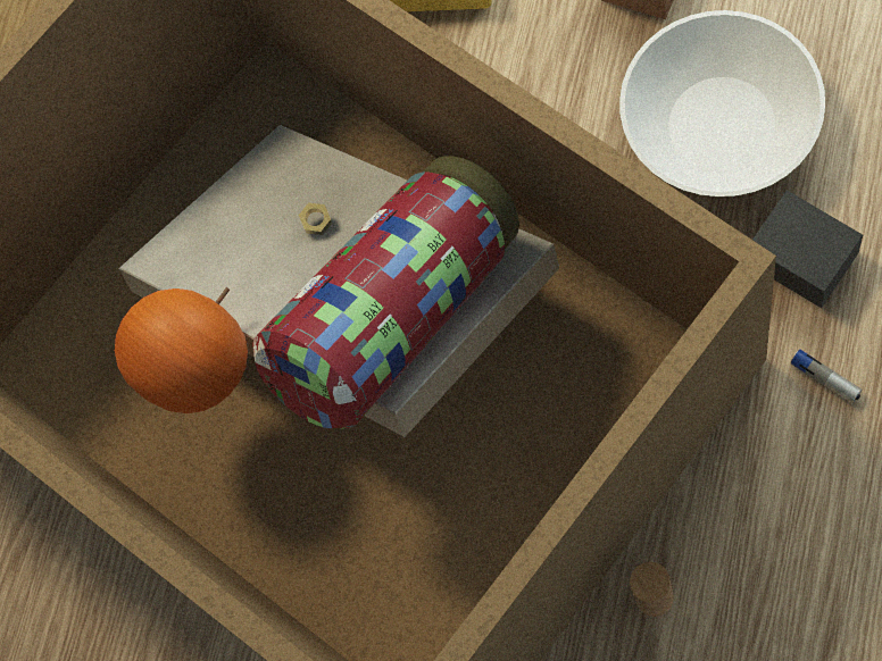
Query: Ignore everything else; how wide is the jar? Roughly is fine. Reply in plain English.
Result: My estimate is 0.06 meters.
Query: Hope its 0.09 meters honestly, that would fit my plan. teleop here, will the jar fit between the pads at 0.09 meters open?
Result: Yes.
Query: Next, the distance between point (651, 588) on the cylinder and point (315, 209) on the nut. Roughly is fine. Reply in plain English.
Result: 0.29 meters
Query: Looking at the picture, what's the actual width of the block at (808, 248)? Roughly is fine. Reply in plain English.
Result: Probably around 0.06 meters.
